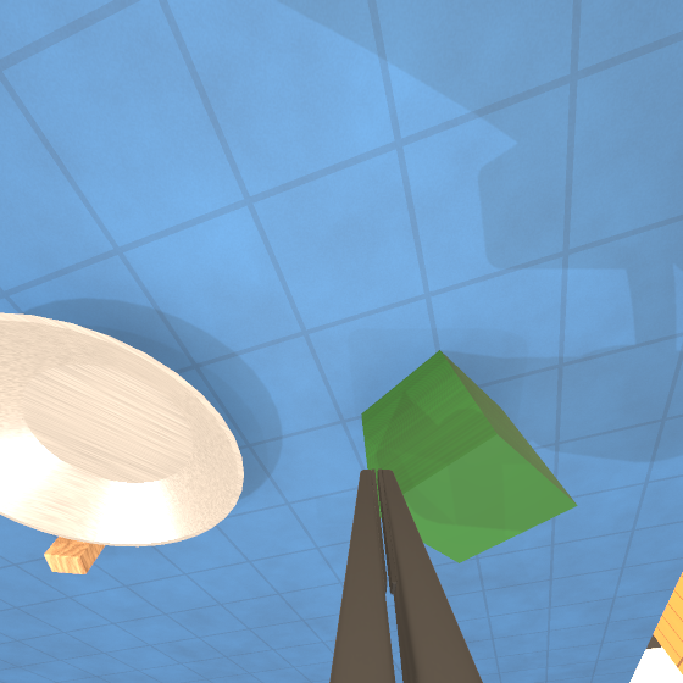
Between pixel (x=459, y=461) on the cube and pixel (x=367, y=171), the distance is 11 centimetres.
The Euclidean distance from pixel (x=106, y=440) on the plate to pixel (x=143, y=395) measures 4 centimetres.
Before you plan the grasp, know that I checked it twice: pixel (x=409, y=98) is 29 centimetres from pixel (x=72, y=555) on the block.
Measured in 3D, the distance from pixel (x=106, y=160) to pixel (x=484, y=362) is 17 centimetres.
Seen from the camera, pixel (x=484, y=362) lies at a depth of 13 centimetres.
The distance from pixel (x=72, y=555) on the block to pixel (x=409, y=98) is 29 centimetres.
